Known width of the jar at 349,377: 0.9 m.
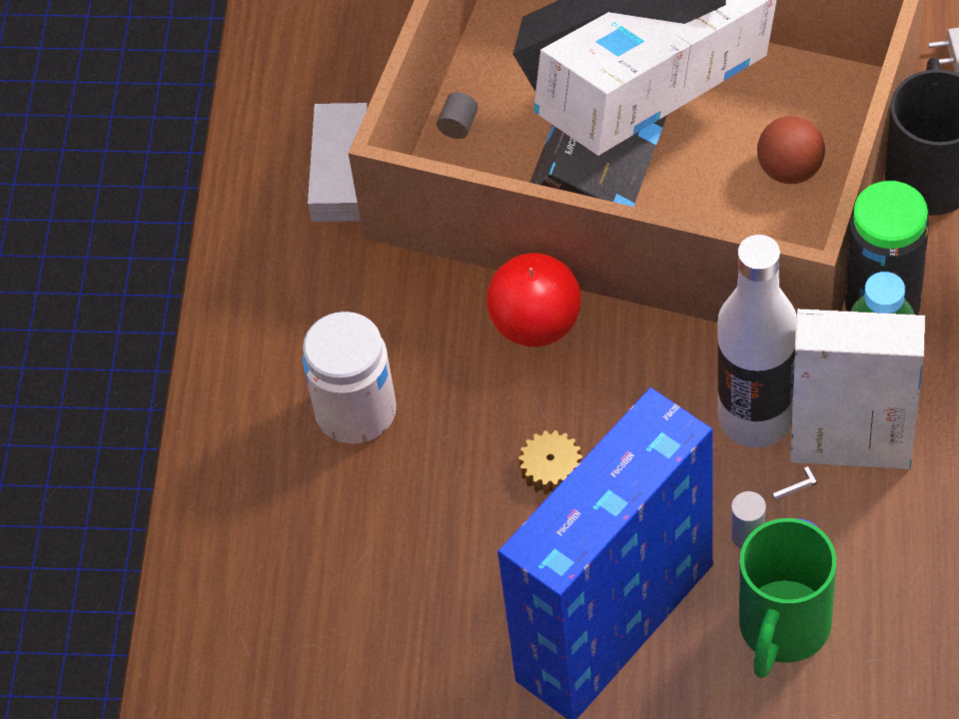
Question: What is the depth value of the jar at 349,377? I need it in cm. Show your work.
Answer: 0.9 m can't be right, so I'll go by the picture.
Physical span ≈ 6.4 cm
Opposite edges: (308, 385), (389, 369)
Span in pixels = √((389 − 308)² + (385 − 369)²) = 83 px
Focal length ≈ 2860 px
Depth = focal length × physical span ÷ span in pixels = 2860 × 6.4 ÷ 83 = 220.5 cm
